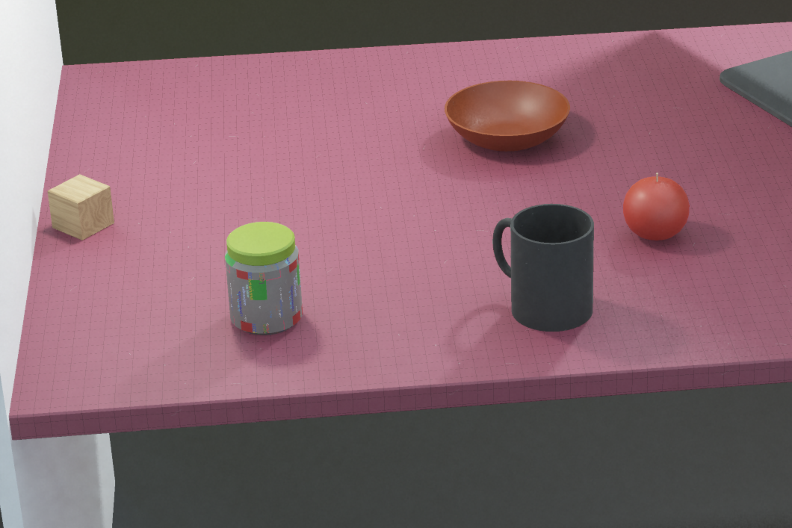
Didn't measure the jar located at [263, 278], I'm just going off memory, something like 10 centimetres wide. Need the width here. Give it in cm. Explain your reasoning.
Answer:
Depth: about 220.4 cm
Opposite edges: (227, 281), (299, 275)
Span in pixels = sqrt((299 - 227)^2 + (281 - 275)^2) = 72 px
Focal length: about 2110 px
Real span = depth * span in pixels / focal length = 220.4 * 72 / 2110 = 7.5 cm
